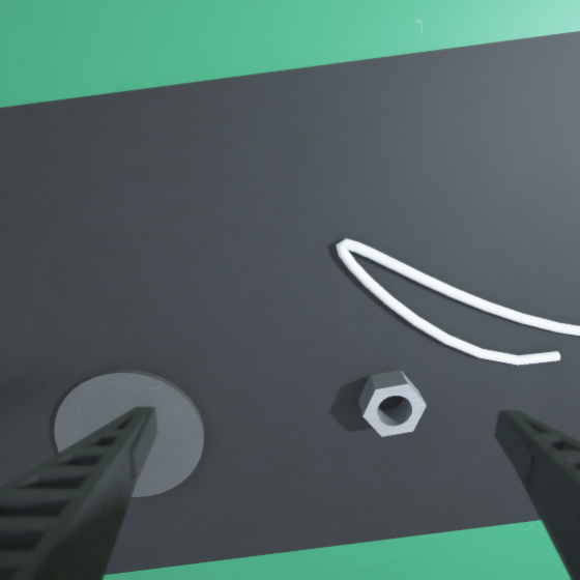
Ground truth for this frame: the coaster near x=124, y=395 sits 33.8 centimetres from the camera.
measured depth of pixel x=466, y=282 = 32.5 centimetres
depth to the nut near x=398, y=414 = 34.6 centimetres
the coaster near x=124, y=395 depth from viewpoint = 33.8 centimetres
